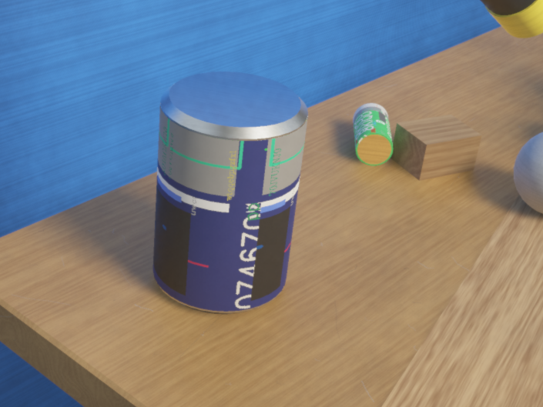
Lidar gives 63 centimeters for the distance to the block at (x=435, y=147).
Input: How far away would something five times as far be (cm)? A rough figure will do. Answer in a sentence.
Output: That comes to 315 centimeters.
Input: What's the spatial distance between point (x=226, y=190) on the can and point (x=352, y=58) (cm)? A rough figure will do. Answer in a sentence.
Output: I get 56 centimeters.
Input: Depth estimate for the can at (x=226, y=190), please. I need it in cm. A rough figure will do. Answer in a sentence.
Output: The camera is 45 centimeters from the can at (x=226, y=190).
